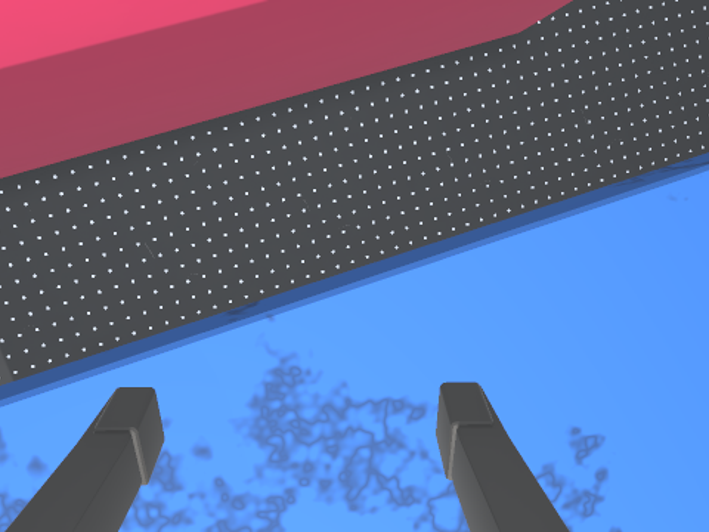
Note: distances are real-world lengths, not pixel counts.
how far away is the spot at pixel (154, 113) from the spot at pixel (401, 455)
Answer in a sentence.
The distance is about 640 mm.
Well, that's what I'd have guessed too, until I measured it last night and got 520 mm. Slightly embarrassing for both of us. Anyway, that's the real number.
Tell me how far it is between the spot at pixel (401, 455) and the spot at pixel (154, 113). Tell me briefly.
Straight line: 520 mm.
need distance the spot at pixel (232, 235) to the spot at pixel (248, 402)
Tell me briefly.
621 mm
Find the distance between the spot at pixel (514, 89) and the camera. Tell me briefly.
Depth: 818 mm.
